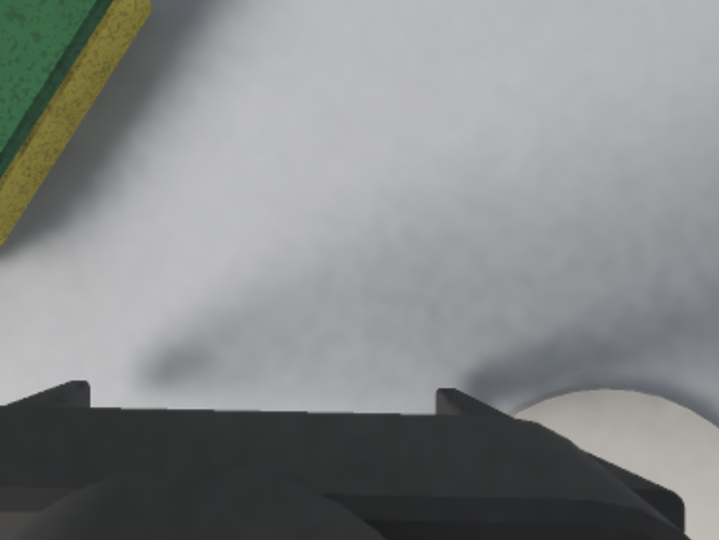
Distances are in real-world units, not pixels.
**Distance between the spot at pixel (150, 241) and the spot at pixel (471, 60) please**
11.7 cm

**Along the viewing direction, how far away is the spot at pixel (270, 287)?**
16.2 cm

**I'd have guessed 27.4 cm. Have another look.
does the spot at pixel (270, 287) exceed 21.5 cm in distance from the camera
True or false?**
False

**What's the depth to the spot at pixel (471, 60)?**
15.7 cm

